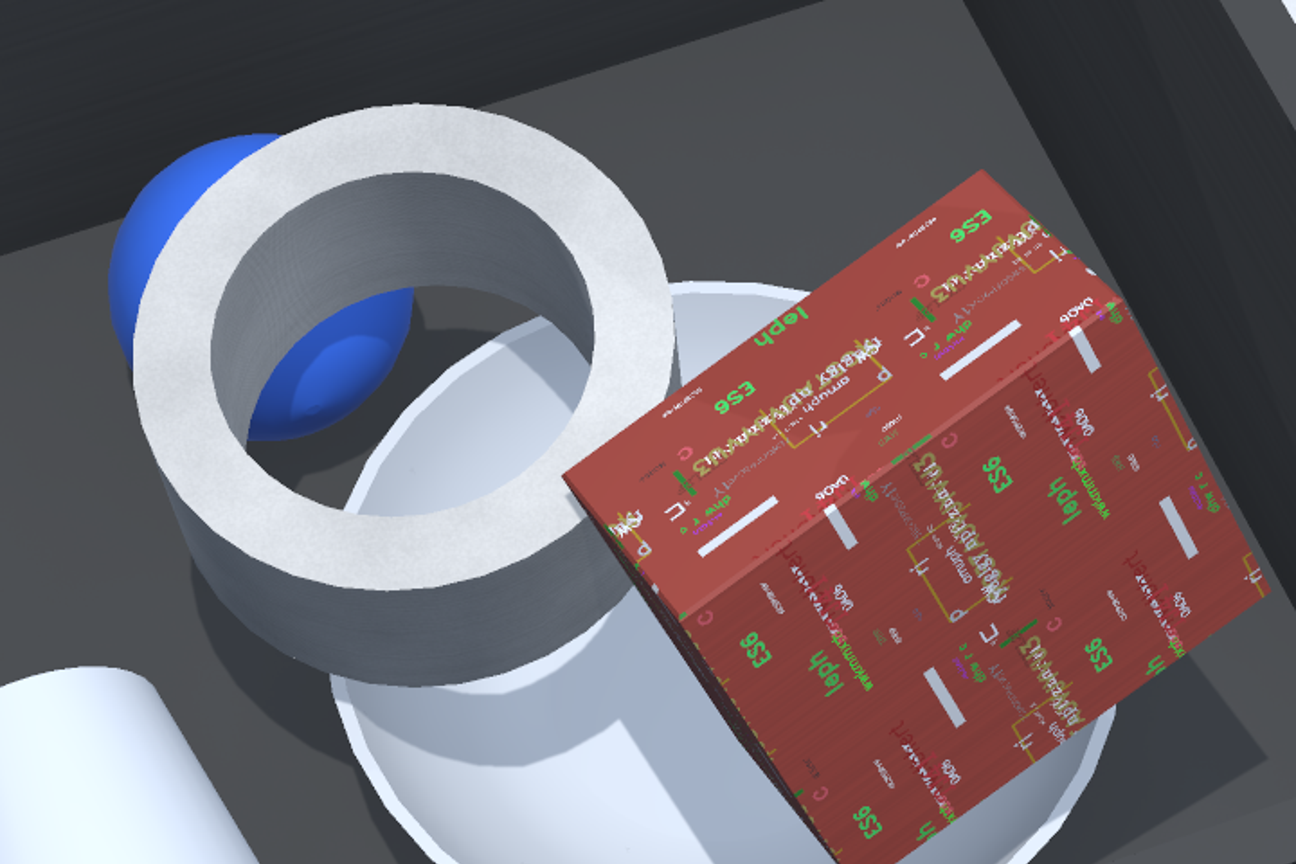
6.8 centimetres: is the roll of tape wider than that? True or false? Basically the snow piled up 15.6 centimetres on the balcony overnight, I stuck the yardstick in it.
true
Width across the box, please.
10.2 centimetres
